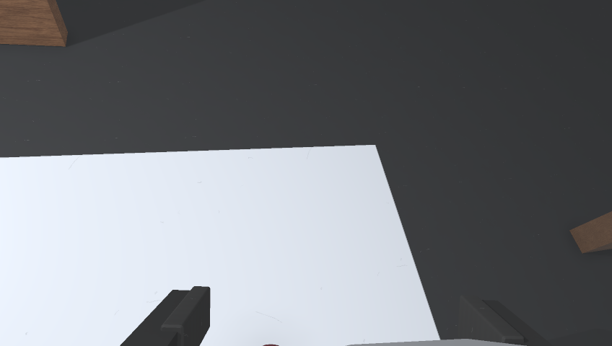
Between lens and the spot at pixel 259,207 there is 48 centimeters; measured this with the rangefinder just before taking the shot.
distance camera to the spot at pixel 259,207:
48 centimeters
